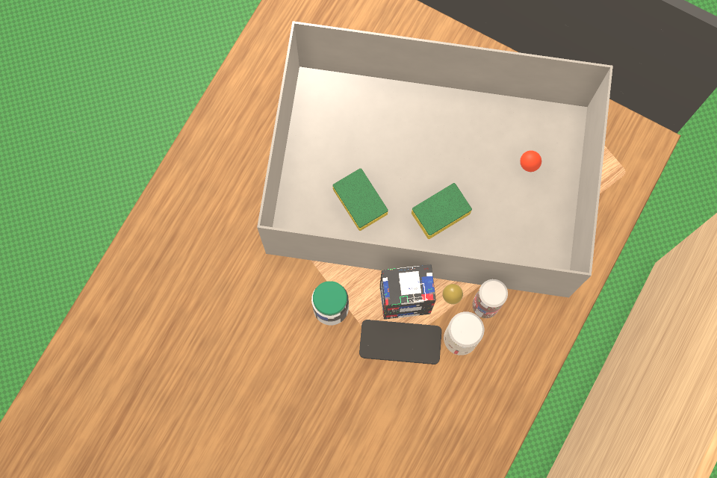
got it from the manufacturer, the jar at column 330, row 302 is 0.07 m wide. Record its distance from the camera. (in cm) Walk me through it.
Physical span ≈ 7.0 cm, as given
Endpoints: (312, 303), (348, 303)
Apparent span = 348 - 312 = 36 px
Focal length ≈ 1160 px
Depth = focal length * physical span / apparent span = 1160 * 7.0 / 36 = 225.6 cm
